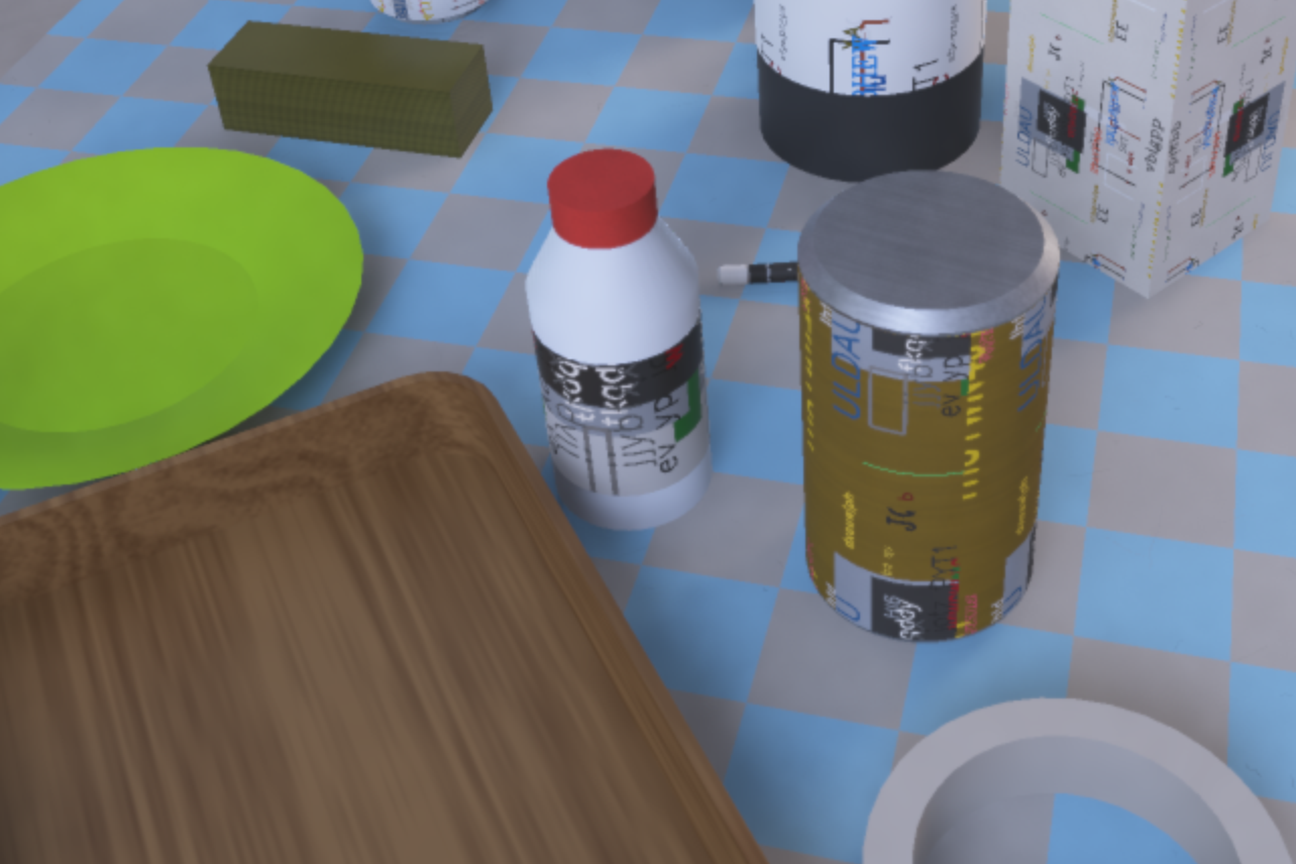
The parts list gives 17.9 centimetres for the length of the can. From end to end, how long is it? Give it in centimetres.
17.9 centimetres
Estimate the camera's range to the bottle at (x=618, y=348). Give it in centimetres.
66.9 centimetres
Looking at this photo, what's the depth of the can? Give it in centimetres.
59 centimetres
